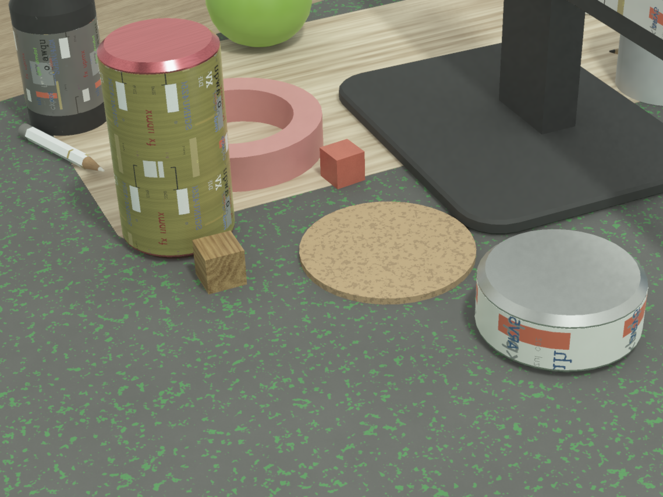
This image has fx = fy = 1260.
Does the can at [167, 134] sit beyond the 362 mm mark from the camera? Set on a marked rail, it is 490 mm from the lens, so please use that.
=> Yes.
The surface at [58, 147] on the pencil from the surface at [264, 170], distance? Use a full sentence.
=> Taking depth into account, the surface at [58, 147] on the pencil and the surface at [264, 170] are 106 mm apart.
